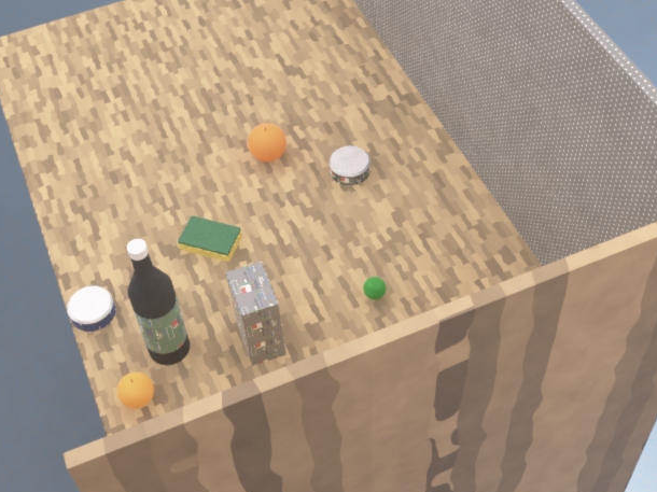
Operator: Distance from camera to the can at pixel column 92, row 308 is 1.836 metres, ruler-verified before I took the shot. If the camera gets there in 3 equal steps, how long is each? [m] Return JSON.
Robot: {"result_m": 0.612}
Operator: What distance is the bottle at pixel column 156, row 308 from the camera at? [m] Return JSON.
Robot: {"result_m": 1.655}
